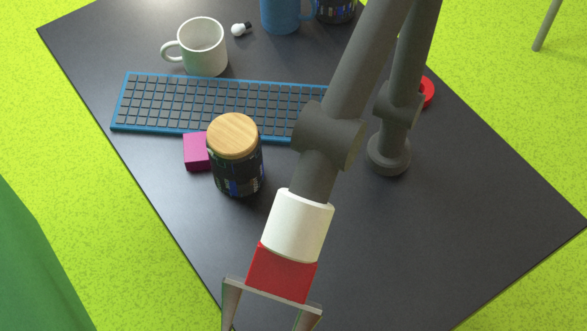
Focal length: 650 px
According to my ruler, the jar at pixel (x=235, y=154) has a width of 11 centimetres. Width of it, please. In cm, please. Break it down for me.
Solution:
Physical size ~ 11.0 cm, as given
There's nothing to calculate: the width is 11.0 cm.
